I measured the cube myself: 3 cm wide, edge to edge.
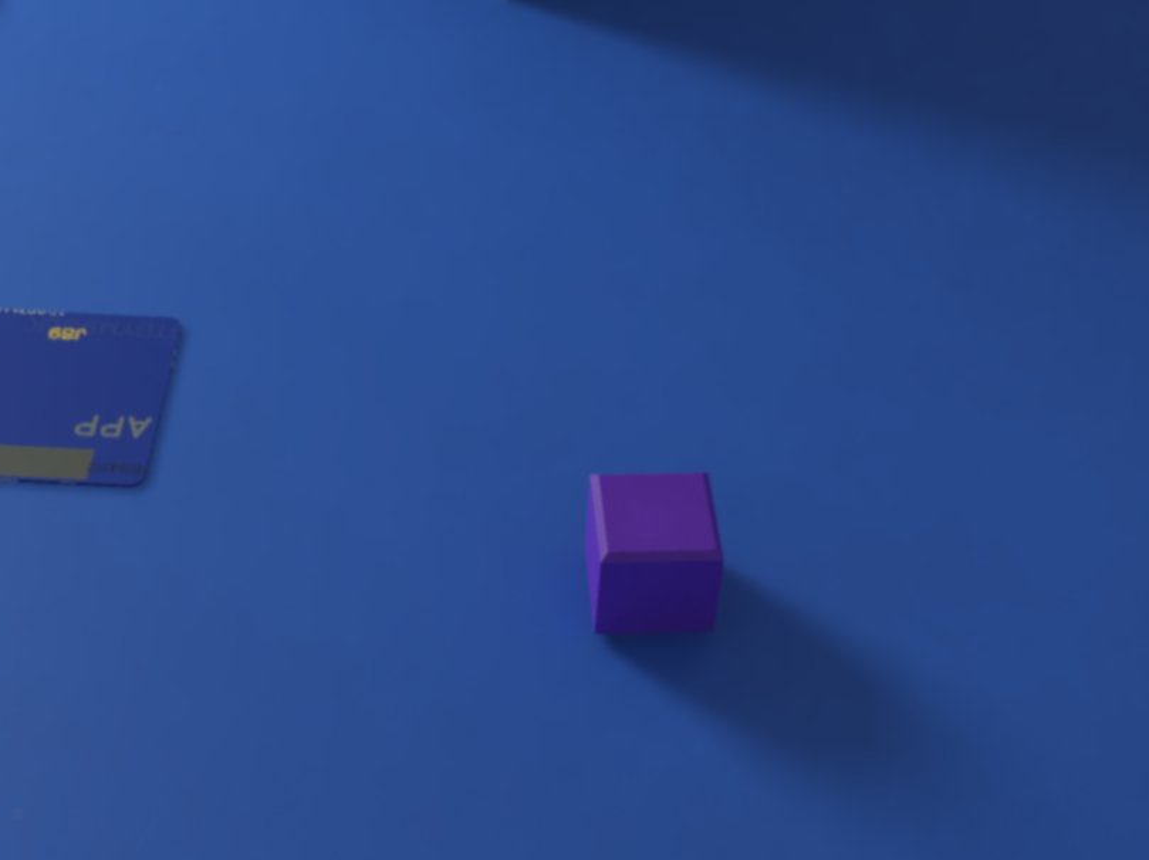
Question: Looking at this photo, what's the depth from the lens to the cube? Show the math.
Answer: True size = 3.0 cm, as given
Opposite edges: (585, 554), (722, 551)
Size in the image = sqrt((722 - 585)**2 + (554 - 551)**2) = 137 px
Focal length ~ 2030 px
Distance = focal length * true size / size in the image = 2030 * 3.0 / 137 = 44.5 cm
